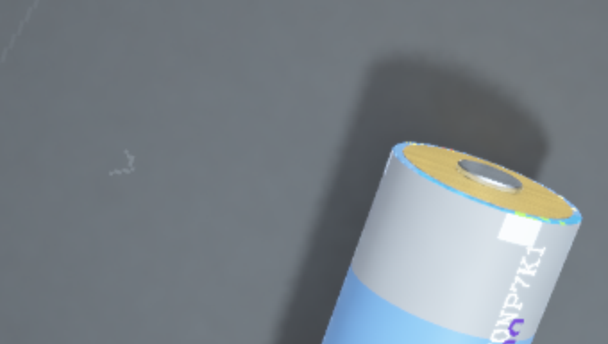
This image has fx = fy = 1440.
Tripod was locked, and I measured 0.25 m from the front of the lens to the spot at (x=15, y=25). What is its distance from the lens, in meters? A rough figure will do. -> The spot at (x=15, y=25) is at a depth of 0.25 m.
